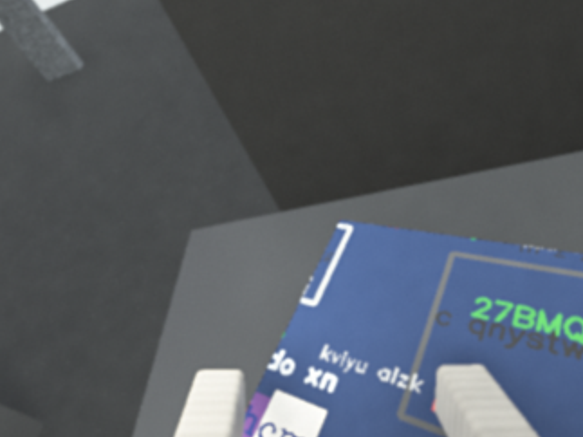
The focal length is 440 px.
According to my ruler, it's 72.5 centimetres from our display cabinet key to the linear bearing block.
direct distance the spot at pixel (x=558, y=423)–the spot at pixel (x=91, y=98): 259.8 centimetres.
